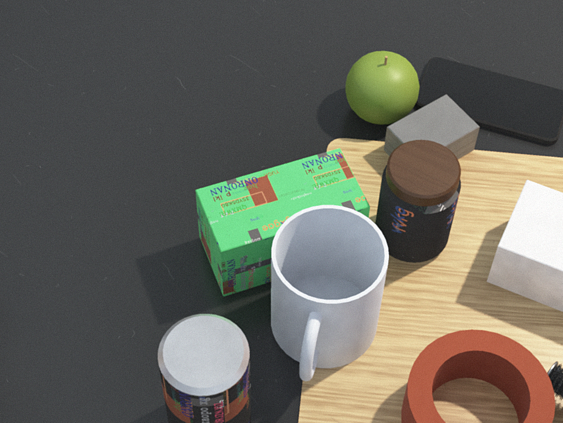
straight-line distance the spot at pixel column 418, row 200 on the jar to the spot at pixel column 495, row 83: 24.8 centimetres
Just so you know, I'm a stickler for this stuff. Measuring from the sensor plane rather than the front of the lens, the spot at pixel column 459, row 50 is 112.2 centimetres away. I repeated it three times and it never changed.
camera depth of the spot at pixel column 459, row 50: 112.2 centimetres
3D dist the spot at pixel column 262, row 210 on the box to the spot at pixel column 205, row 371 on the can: 18.5 centimetres
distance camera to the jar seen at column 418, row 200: 89.3 centimetres
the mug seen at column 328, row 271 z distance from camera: 95.1 centimetres
